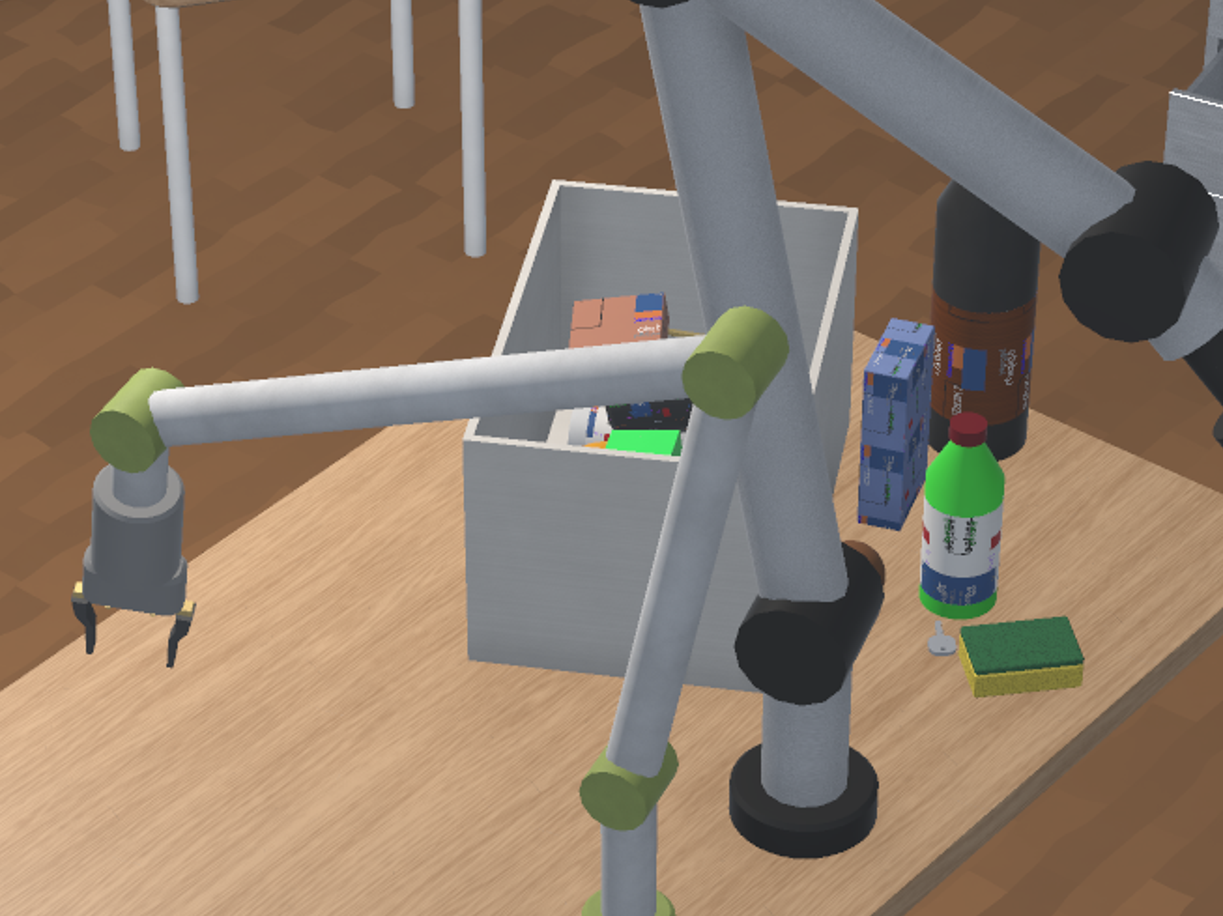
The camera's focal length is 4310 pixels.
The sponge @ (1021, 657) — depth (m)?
3.42 m
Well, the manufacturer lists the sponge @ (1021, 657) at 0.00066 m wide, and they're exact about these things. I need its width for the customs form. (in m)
I think there's been a mix-up: it looks like 0.06 m, not 0.00066 m.
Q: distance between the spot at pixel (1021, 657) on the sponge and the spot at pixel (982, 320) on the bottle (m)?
0.32 m
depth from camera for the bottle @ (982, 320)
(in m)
3.59 m
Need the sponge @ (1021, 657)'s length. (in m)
0.09 m
